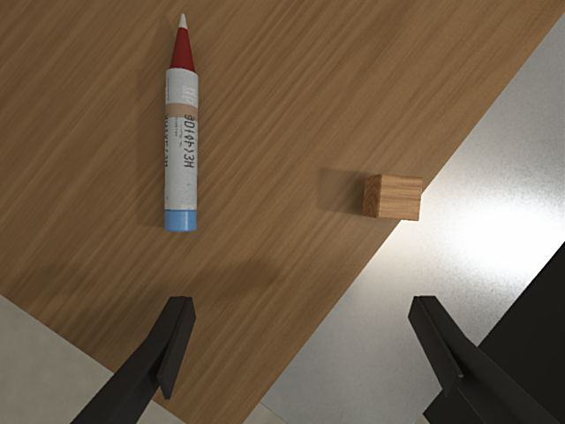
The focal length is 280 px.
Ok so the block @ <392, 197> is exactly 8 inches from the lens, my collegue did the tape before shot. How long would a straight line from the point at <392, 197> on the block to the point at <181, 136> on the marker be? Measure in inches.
Straight line: 6 inches.
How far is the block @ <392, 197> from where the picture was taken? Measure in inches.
No need to estimate: it's 8 inches.
